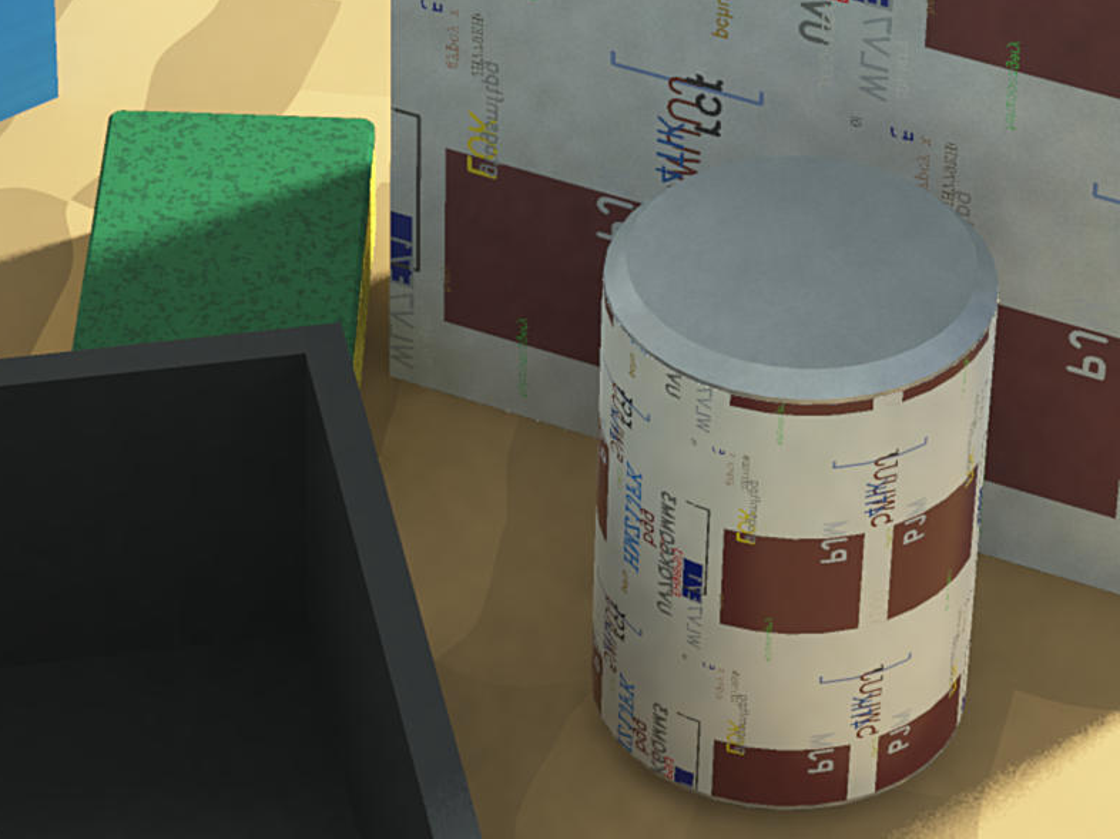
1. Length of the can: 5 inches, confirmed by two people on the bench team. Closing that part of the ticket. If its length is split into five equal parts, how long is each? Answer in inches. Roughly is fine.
1 inch
